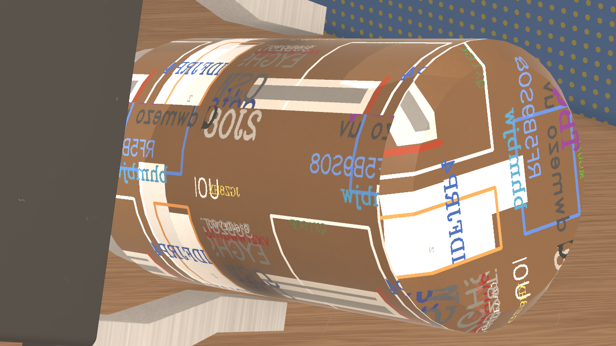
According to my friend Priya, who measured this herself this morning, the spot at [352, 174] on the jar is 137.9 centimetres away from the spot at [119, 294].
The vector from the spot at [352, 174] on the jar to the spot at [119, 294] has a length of 137.9 centimetres.
